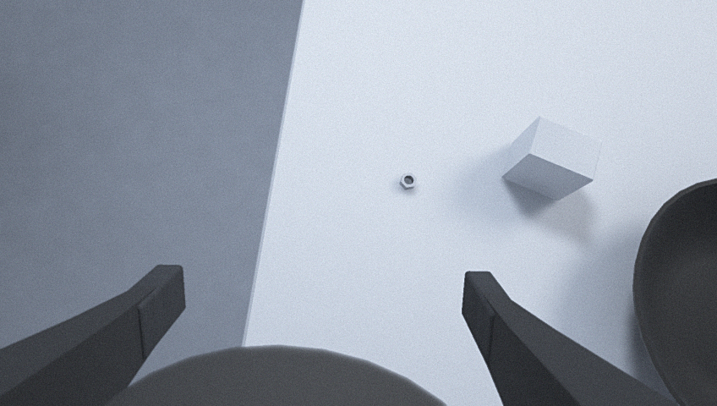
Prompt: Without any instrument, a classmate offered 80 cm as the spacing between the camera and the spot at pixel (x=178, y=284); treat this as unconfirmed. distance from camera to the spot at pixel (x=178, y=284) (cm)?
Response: 15.9

